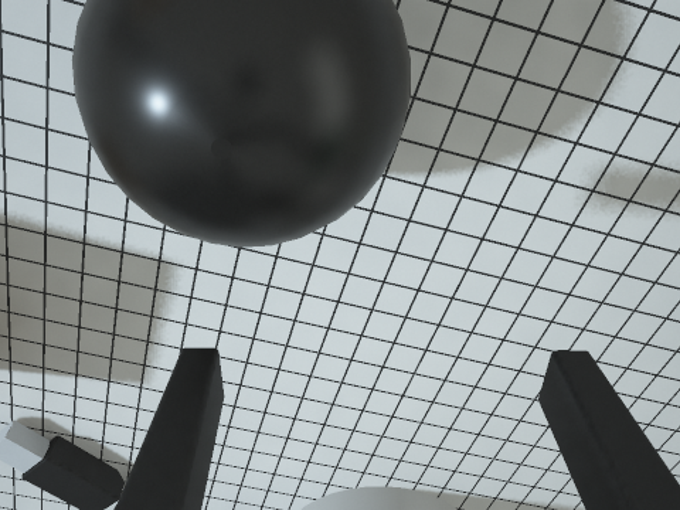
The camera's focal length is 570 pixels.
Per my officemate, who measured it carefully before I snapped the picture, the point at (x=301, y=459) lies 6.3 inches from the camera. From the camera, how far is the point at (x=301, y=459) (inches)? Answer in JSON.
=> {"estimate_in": 6.3}
